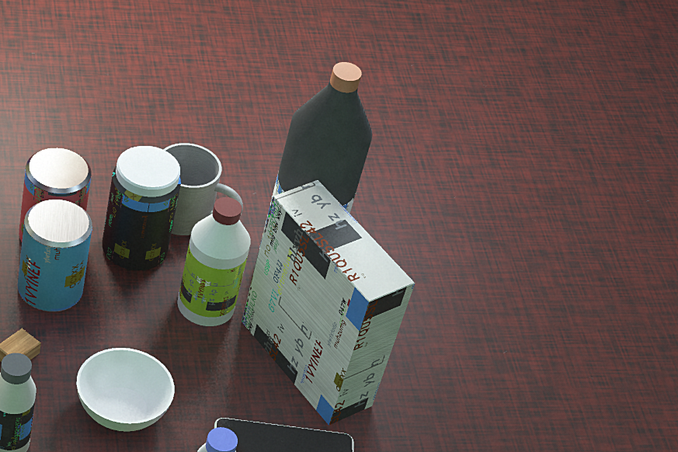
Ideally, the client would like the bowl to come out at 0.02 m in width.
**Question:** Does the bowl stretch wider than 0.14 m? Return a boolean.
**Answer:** false

